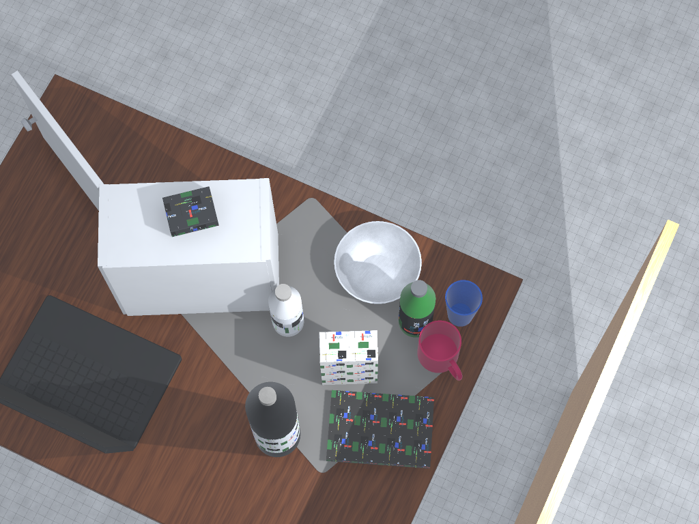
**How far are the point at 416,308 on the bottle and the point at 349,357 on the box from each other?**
16 cm

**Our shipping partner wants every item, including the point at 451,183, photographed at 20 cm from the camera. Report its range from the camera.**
360 cm

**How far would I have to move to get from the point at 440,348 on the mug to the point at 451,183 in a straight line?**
88 cm

